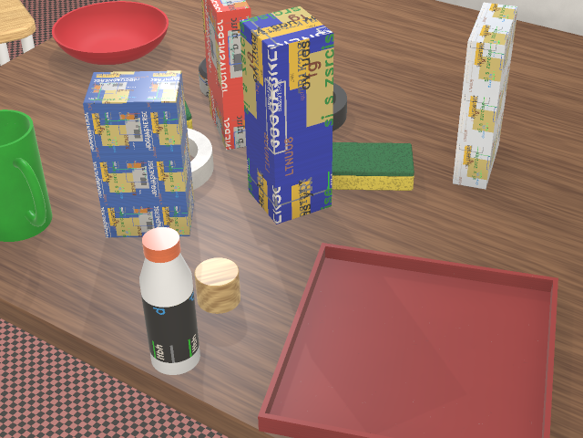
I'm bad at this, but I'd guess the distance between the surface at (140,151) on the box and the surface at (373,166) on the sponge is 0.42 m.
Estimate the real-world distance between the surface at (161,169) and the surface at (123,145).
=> The distance is about 0.044 m.
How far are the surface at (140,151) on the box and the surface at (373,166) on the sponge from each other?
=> approx 0.262 m
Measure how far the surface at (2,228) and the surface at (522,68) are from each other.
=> It comes to 0.698 m.
